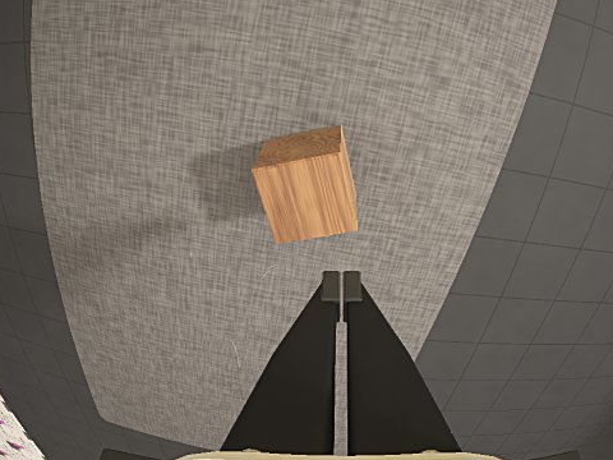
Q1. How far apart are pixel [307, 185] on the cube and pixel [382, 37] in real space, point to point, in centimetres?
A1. about 8.1 cm

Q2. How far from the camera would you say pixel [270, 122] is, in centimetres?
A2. about 21.2 cm

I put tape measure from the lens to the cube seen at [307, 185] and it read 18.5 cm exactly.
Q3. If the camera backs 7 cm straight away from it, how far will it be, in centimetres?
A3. 25.5 cm

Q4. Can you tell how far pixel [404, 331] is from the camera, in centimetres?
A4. about 28.3 cm

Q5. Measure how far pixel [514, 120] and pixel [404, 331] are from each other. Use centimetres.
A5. about 16.1 cm

